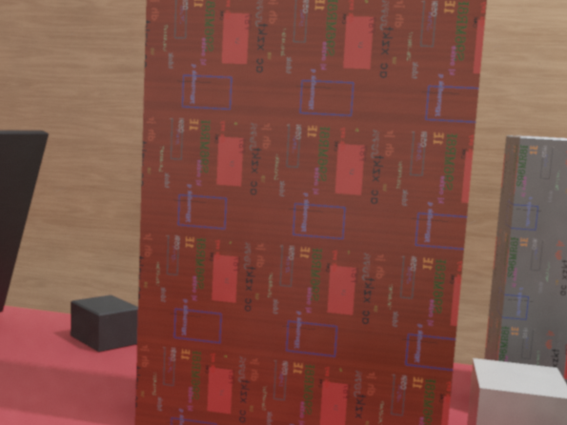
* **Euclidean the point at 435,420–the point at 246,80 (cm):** 23.5
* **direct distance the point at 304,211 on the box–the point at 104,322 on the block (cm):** 26.3
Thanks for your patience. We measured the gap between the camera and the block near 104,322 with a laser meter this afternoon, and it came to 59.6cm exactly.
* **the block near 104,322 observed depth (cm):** 59.6
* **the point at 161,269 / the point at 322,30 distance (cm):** 17.8
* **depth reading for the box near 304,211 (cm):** 41.8
